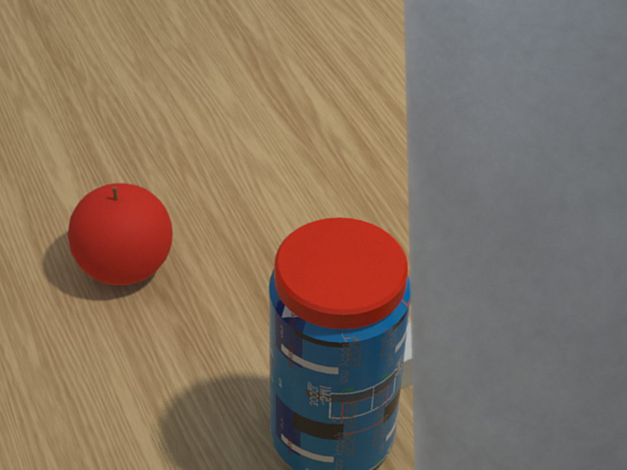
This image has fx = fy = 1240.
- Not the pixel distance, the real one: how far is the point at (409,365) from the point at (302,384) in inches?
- It comes to 4.7 inches.
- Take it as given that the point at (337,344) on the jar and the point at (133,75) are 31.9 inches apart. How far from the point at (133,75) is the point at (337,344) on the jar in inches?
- From what you told me, 31.9 inches.
